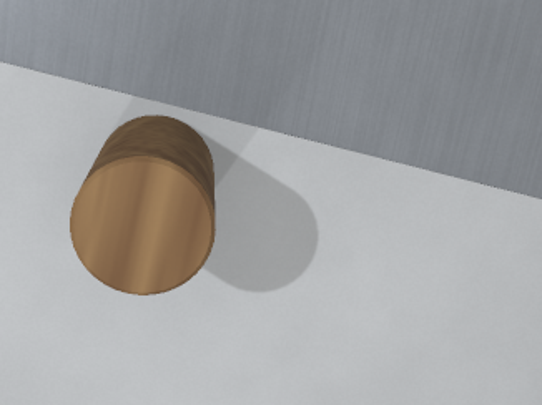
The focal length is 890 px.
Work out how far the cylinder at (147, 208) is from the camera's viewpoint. Its depth is about 17.7 centimeters.
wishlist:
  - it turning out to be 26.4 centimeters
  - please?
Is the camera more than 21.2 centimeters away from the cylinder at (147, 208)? no
